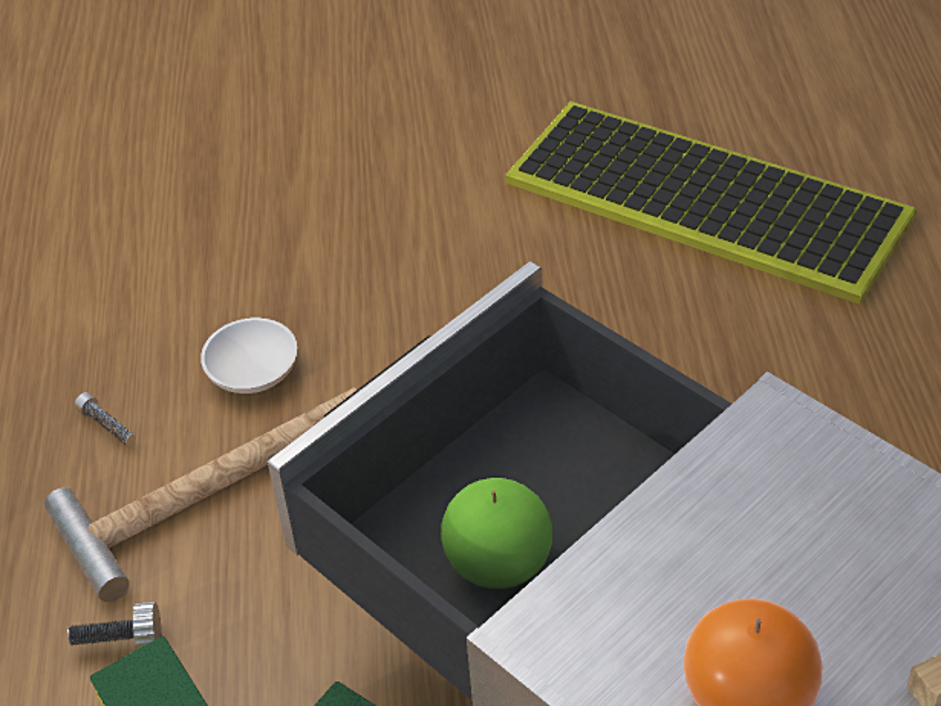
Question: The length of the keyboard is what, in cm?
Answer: ~36 cm

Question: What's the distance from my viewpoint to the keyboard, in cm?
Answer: ~148 cm

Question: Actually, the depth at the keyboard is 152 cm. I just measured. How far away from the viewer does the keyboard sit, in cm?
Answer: 152 cm

